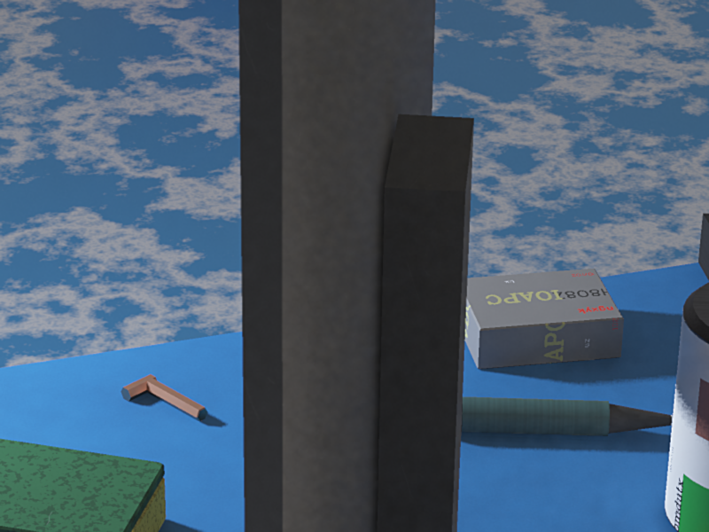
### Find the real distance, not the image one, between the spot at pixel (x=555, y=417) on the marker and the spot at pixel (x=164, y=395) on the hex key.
Around 19.1 cm.

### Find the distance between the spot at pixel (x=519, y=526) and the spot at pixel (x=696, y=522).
Around 8 cm.

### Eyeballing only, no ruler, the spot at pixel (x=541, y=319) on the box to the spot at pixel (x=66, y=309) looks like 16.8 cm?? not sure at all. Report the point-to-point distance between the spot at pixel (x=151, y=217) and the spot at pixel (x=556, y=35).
Around 76.6 cm.

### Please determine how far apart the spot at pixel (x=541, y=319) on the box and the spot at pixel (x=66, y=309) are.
Around 139.5 cm.

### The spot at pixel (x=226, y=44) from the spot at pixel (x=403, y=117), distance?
Around 241.4 cm.

